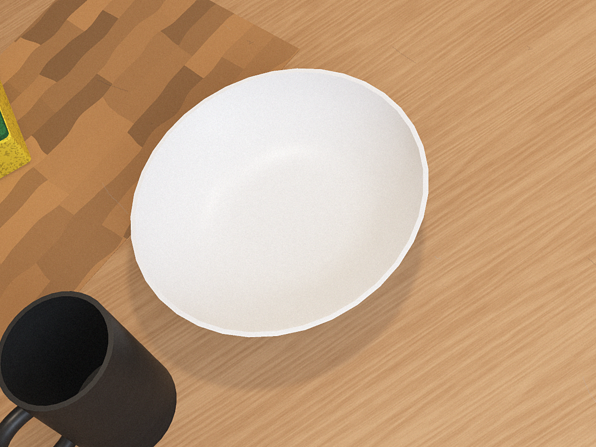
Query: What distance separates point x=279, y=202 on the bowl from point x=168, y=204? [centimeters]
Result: 7.1 centimetres
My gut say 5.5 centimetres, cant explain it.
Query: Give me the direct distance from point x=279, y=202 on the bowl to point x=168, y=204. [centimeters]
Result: 7.1 centimetres
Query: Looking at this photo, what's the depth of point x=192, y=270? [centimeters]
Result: 62.4 centimetres
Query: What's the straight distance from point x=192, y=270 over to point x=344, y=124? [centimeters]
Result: 13.4 centimetres
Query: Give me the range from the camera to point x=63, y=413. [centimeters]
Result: 51.7 centimetres
